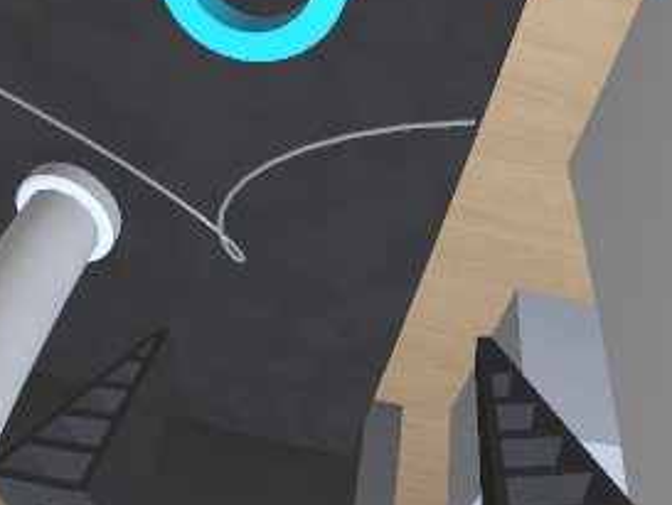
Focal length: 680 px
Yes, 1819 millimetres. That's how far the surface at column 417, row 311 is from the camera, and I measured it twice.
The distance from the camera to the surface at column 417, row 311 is 1819 millimetres.
